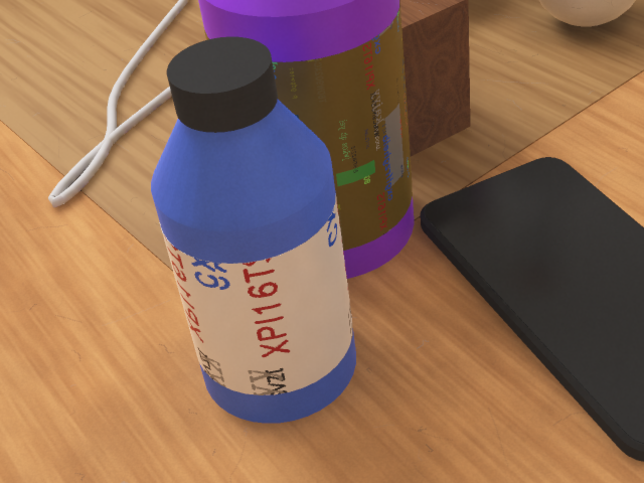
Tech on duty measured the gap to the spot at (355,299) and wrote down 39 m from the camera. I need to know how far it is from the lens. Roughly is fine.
39 m can't be right. It looks like about 39 centimeters.

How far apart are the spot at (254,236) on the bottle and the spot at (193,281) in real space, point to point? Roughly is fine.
approx. 3 centimeters

